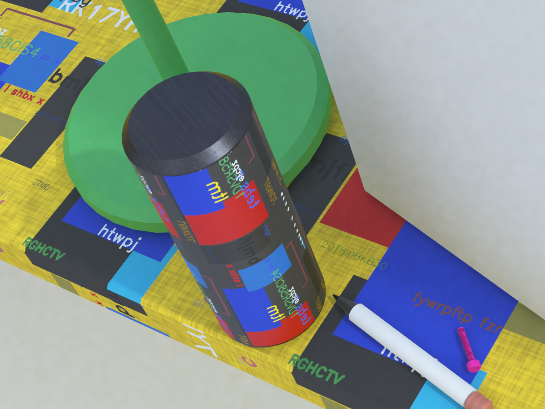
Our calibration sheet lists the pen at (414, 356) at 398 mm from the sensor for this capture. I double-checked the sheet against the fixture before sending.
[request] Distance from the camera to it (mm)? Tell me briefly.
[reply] The camera is 398 mm from the pen at (414, 356).
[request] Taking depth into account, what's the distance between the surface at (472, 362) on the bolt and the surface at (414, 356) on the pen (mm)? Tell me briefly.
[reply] 19 mm
